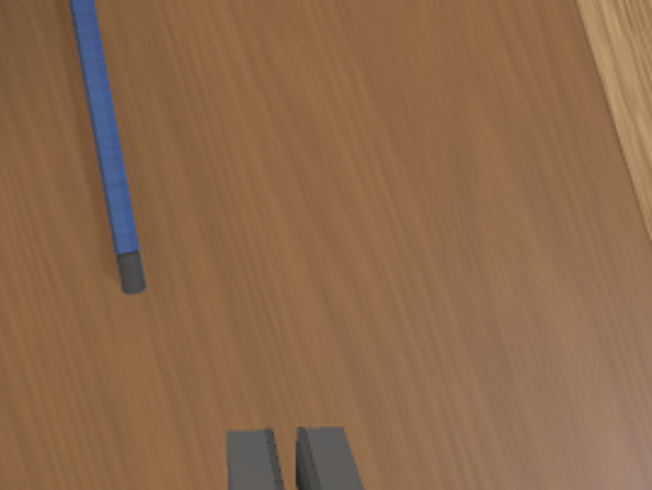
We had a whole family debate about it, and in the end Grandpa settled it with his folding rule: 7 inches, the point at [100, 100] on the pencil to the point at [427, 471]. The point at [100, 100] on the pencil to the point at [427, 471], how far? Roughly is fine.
7 inches
